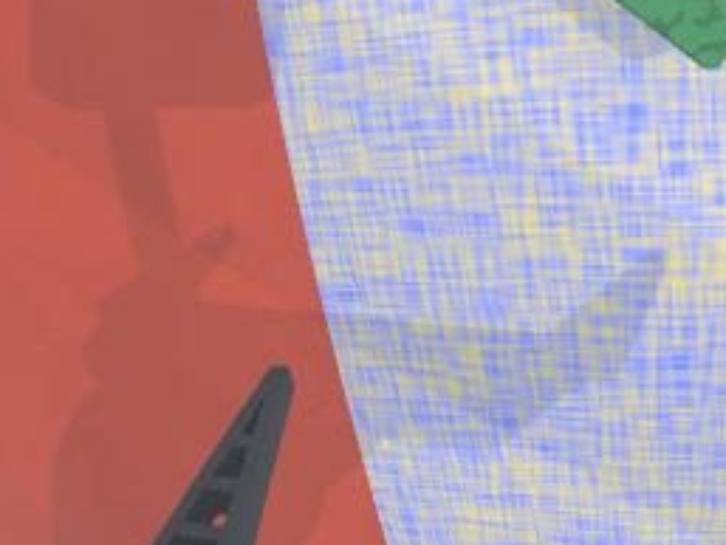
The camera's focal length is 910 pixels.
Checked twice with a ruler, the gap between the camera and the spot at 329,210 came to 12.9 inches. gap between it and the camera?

12.9 inches

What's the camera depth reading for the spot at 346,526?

16.2 inches

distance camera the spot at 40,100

14 inches

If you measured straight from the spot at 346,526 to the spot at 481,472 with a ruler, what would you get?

3.2 inches

